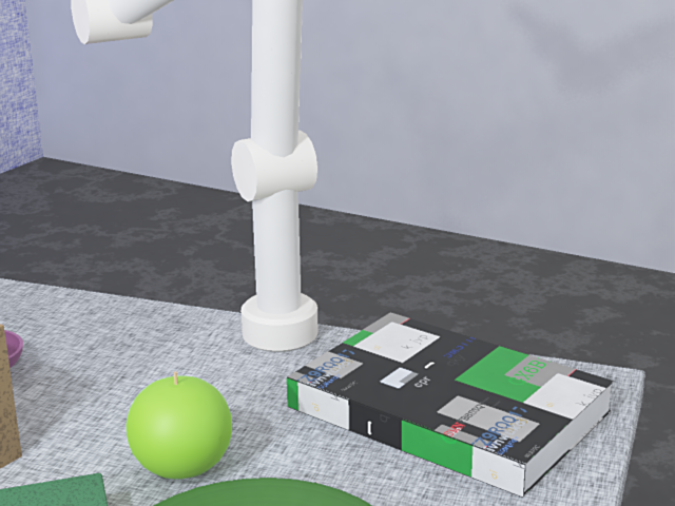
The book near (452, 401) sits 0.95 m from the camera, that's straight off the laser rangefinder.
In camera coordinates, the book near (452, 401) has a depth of 0.95 m.
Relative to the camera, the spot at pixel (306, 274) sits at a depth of 3.426 m.
